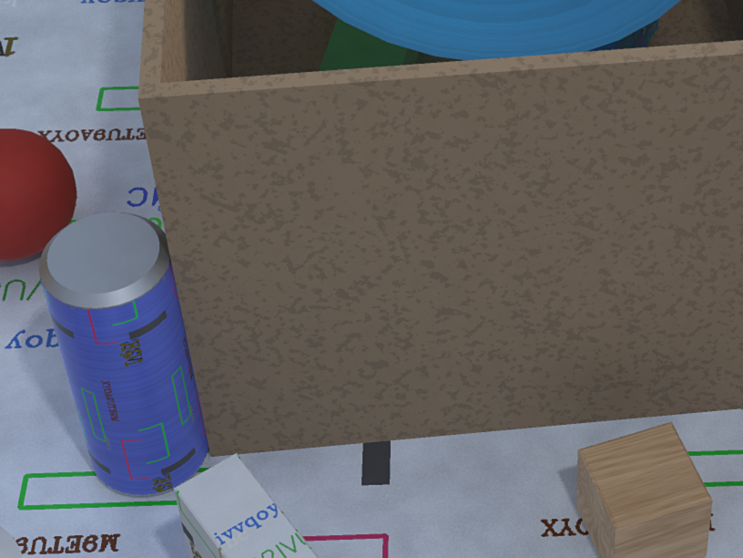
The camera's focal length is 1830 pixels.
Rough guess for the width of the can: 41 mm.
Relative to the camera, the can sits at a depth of 747 mm.
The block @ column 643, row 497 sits 767 mm from the camera.
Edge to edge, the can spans 51 mm.
